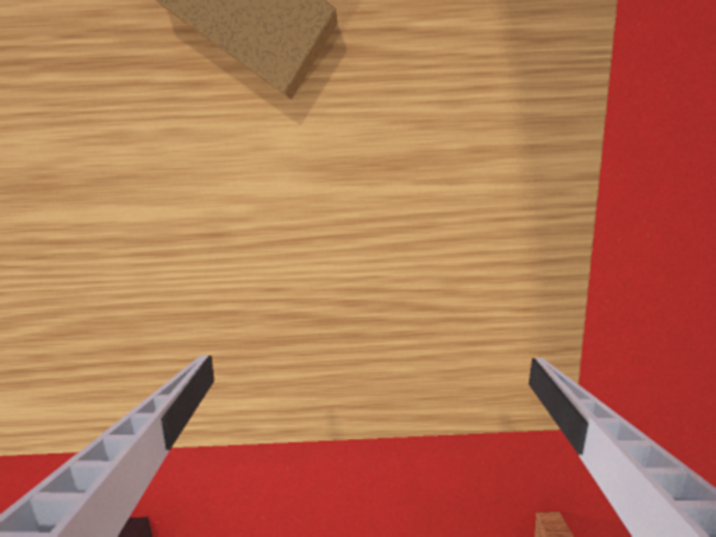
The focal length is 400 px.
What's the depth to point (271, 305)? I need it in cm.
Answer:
That's 28.1 cm.
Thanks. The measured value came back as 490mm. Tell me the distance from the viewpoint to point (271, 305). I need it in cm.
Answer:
49 cm, as you mentioned.
